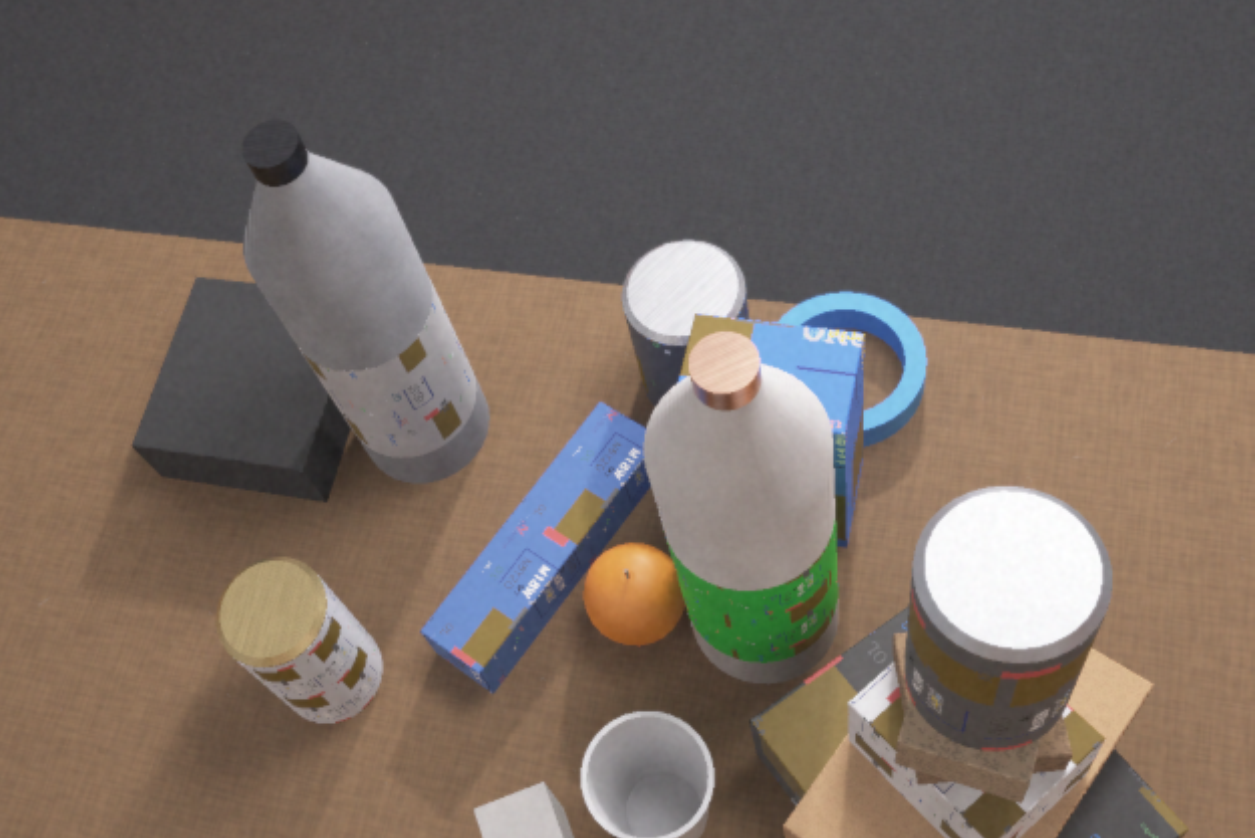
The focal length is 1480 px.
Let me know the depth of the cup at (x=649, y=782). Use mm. Approx. 859 millimetres
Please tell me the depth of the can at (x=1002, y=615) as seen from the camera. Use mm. Approx. 505 millimetres
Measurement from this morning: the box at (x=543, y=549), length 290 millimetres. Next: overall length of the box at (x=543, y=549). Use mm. 290 millimetres
